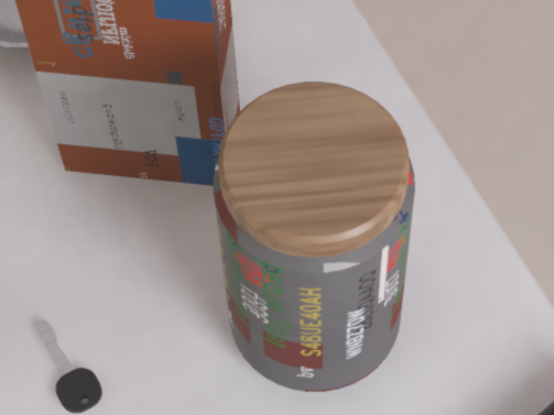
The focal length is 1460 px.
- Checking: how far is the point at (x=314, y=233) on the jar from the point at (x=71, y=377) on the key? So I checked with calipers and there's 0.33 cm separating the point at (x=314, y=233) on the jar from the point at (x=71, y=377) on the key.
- That 0.33 cm doesn't fit this picture. I'd estimate 18.6 cm.
